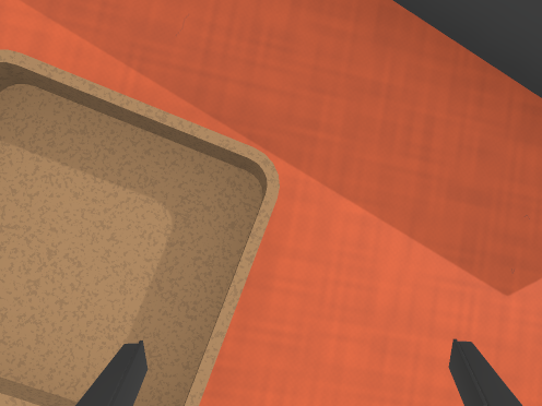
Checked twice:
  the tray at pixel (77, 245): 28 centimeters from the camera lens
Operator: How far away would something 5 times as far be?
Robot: 140 centimeters
